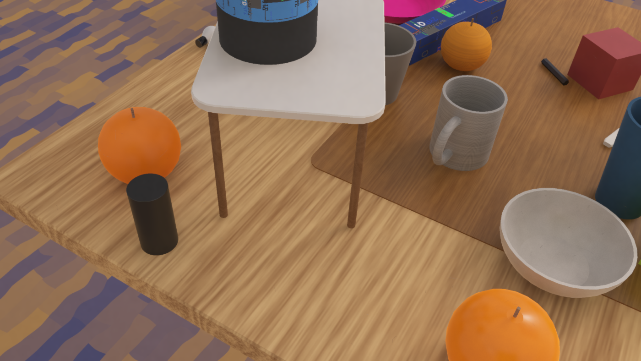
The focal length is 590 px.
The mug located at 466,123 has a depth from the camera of 59.4 cm.
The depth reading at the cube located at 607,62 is 71.7 cm.
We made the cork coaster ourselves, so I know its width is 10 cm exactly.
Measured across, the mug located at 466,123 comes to 6.4 cm.
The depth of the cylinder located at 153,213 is 50 cm.
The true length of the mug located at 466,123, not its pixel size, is 10.3 cm.
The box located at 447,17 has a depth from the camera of 80.5 cm.
